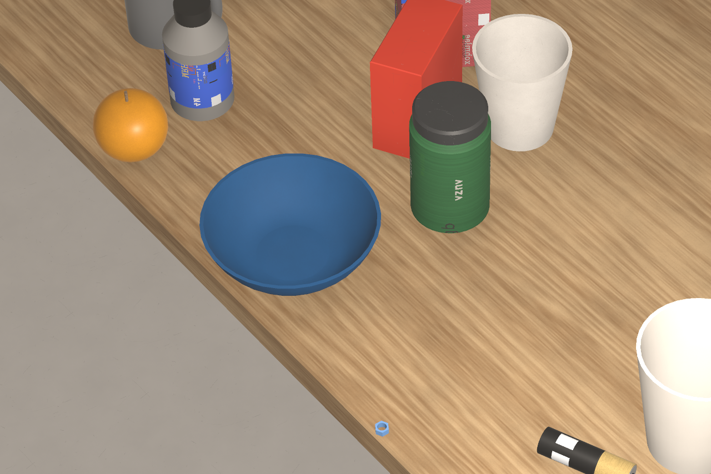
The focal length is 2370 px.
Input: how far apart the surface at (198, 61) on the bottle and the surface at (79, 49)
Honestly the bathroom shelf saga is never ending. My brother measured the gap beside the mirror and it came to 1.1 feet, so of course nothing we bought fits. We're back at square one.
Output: 0.5 feet
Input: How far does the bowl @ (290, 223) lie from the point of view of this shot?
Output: 6.1 feet
